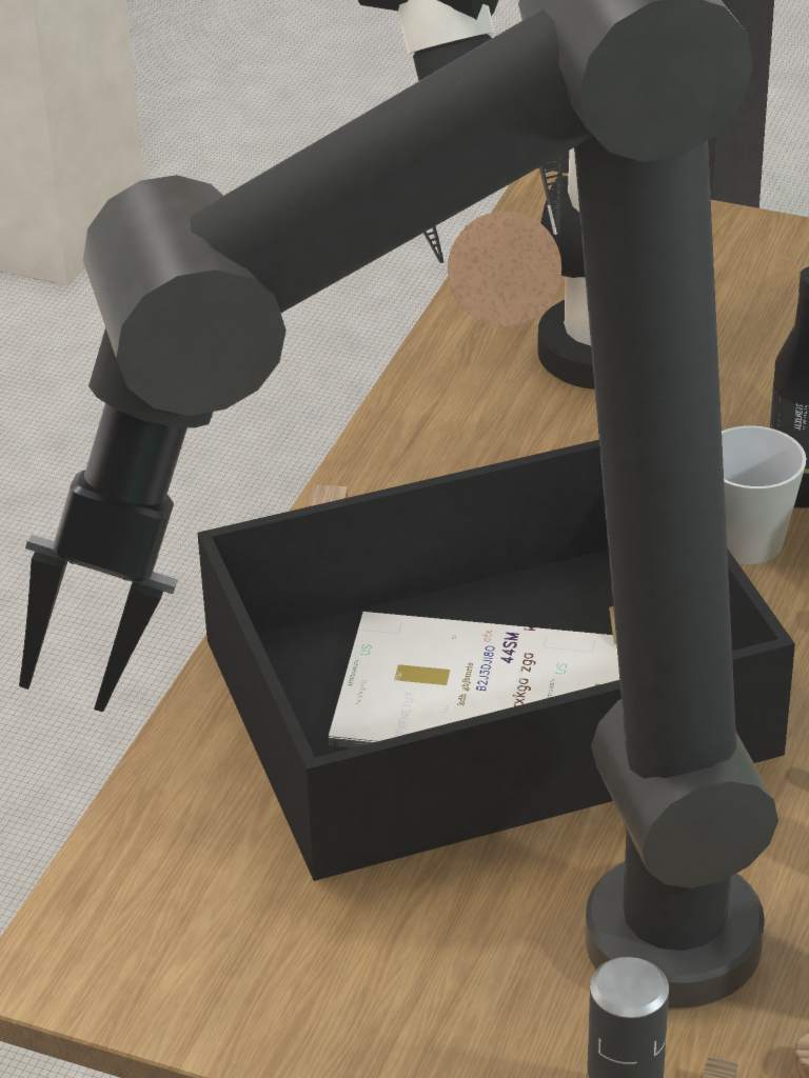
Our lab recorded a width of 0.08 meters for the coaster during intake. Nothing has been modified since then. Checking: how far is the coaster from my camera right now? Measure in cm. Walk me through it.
True size = 8.0 cm (given)
Opposite edges: (448, 268), (560, 268)
Size in pixels = 560 − 448 = 112 px
Focal length ≈ 2630 px
Distance = focal length × true size / size in pixels = 2630 × 8.0 / 112 = 187.9 cm
